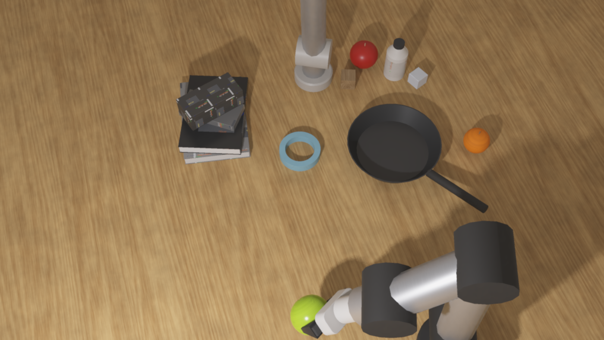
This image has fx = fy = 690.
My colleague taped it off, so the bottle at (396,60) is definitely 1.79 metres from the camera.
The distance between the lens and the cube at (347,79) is 1.82 metres.
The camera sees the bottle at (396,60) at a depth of 1.79 metres.
